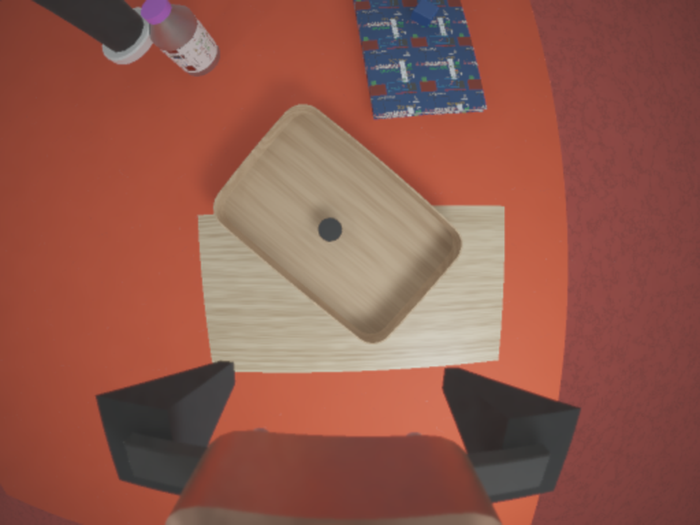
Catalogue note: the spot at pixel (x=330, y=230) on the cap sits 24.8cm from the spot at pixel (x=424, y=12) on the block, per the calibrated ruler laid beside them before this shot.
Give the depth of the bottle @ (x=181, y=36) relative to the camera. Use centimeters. 25.1
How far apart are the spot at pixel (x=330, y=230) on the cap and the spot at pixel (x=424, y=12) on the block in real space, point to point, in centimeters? 24.8
